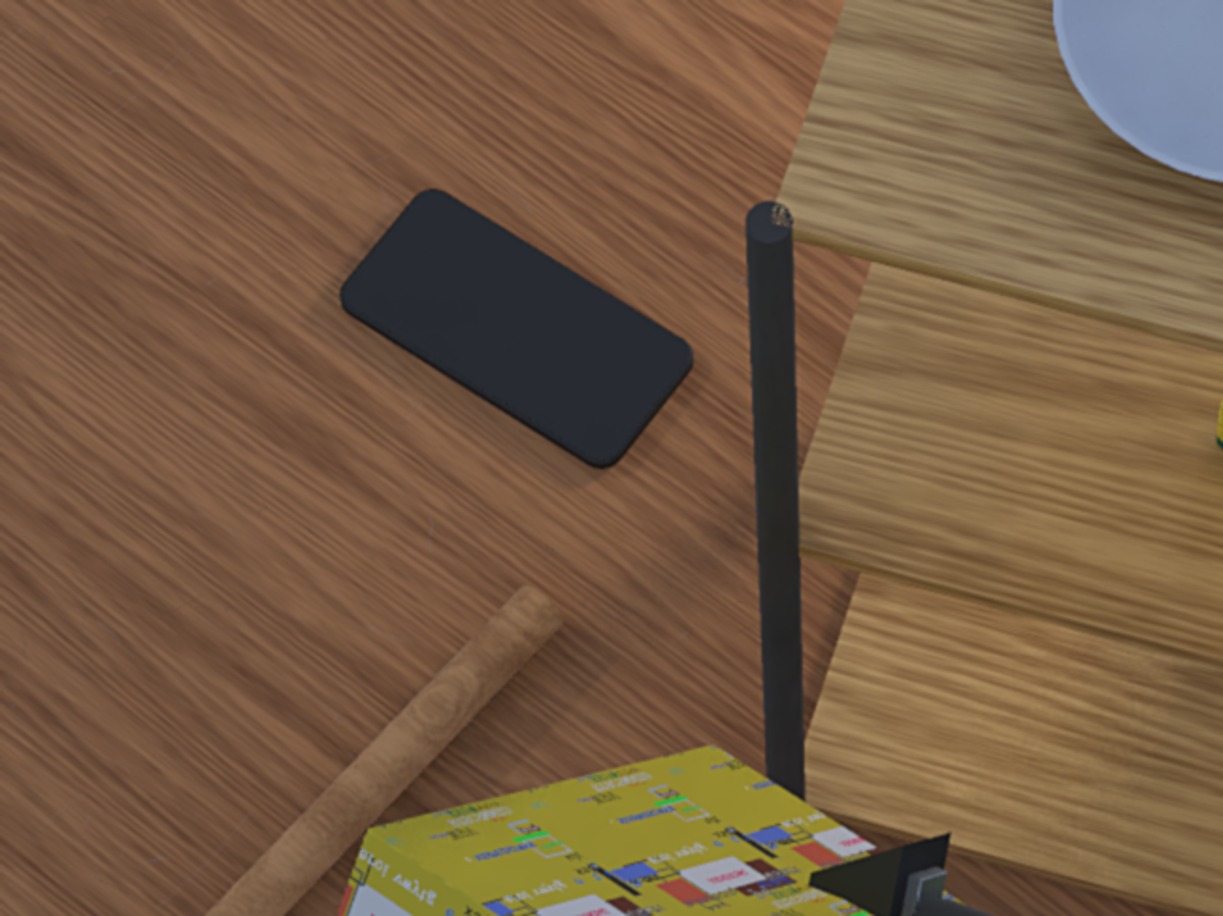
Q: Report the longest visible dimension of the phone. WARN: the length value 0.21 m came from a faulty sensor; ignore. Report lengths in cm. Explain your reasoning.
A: Distance ≈ 265.0 cm
Edge pixels: (379, 241), (655, 414)
Apparent size = √((655 − 379)² + (414 − 241)²) = 326 px
Focal length ≈ 5760 px
Real size = distance × apparent size / focal length = 265.0 × 326 / 5760 = 15.0 cm
